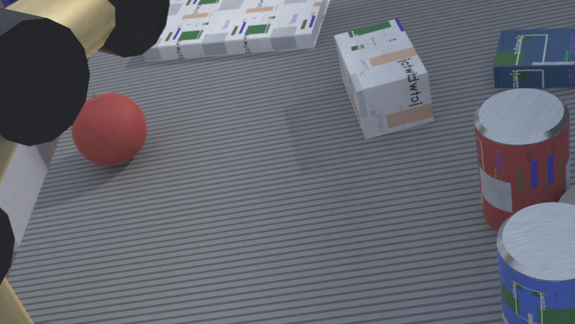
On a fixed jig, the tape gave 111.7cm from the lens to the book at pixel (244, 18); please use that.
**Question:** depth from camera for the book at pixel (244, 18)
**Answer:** It's 111.7cm.

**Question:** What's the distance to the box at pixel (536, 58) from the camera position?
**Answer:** The camera is 88.3cm from the box at pixel (536, 58).

